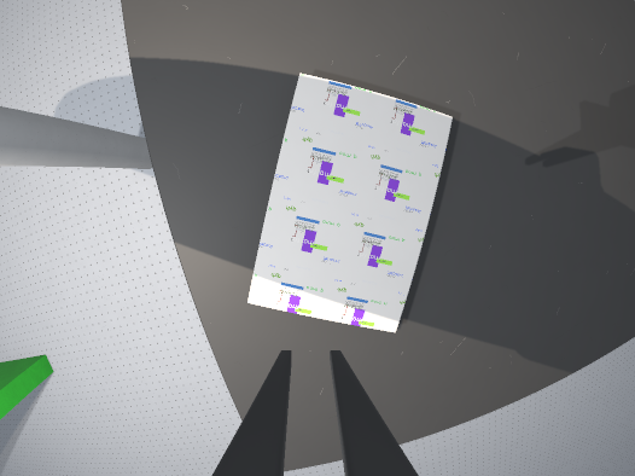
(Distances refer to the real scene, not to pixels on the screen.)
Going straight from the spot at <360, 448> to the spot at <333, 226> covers 28.9 centimeters.
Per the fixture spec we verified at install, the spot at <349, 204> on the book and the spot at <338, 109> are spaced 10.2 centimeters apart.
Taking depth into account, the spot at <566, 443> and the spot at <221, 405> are 172.2 centimeters apart.
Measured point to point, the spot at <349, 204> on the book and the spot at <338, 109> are 10.2 centimeters apart.
